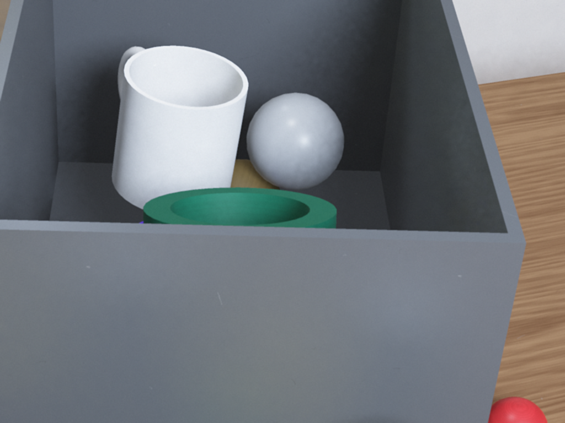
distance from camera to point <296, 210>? 30.3 inches, roughly.
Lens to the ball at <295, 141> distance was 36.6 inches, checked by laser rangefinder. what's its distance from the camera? Depth: 36.6 inches.
